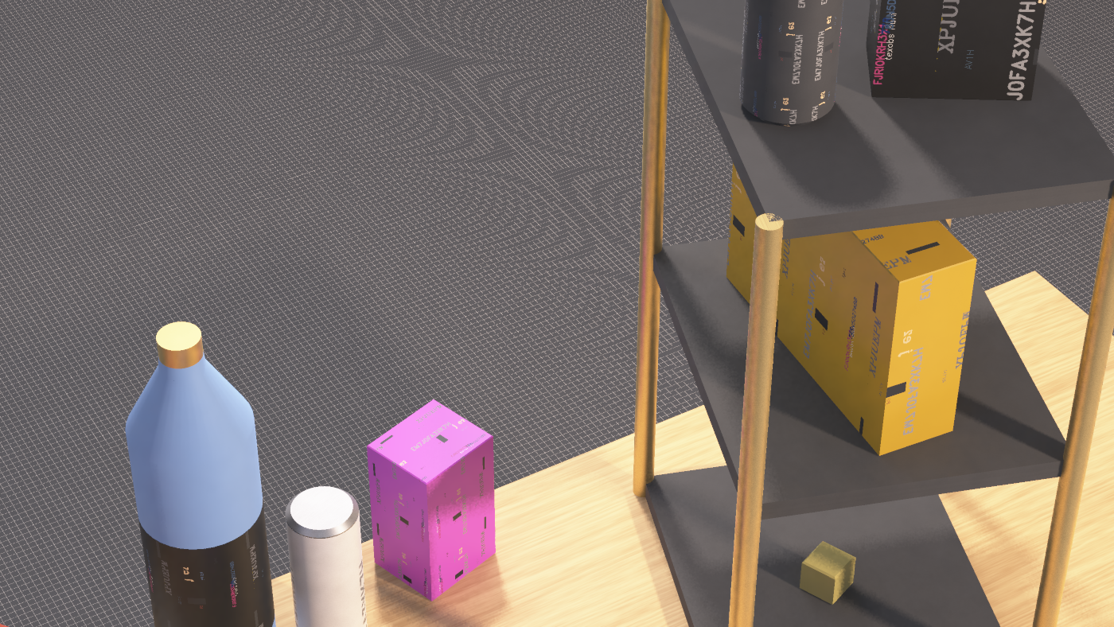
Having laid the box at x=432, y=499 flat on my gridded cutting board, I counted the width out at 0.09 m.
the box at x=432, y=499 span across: 0.09 m
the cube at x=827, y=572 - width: 0.04 m
